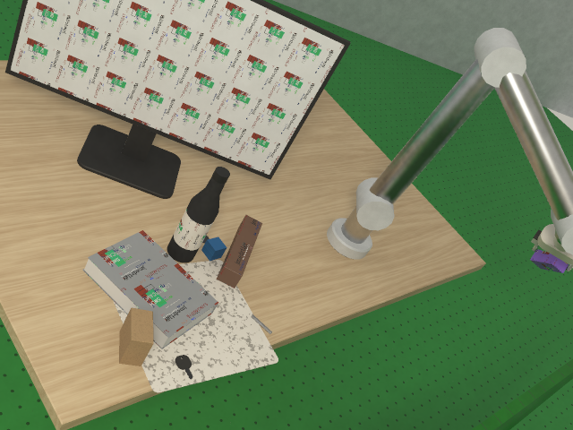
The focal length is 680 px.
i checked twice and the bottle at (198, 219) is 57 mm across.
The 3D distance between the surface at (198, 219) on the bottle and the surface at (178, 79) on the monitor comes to 296 mm.
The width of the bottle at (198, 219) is 57 mm.
